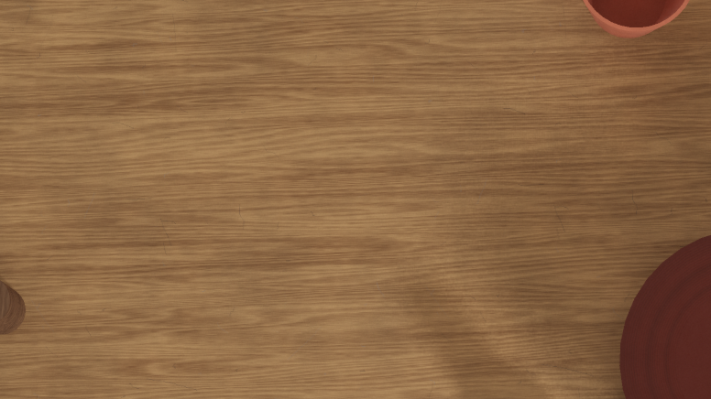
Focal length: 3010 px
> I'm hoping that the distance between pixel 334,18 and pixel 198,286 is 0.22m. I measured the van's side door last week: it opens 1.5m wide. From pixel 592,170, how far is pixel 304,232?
Taking depth into account, pixel 592,170 and pixel 304,232 are 0.22m apart.
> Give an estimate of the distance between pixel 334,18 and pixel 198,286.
As the crow flies, pixel 334,18 to pixel 198,286 is 0.23m.
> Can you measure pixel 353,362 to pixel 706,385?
As the crow flies, pixel 353,362 to pixel 706,385 is 0.27m.
